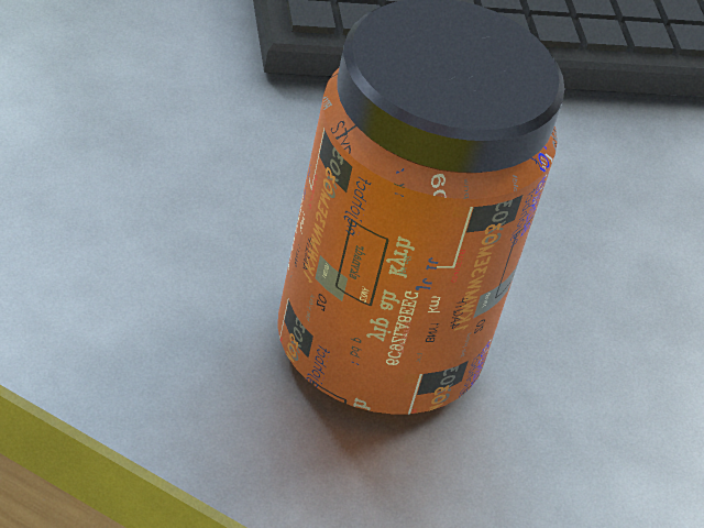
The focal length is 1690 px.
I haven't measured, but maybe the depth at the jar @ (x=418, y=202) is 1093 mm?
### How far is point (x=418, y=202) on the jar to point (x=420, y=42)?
The 3D distance between point (x=418, y=202) on the jar and point (x=420, y=42) comes to 45 mm.

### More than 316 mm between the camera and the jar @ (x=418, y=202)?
Yep.

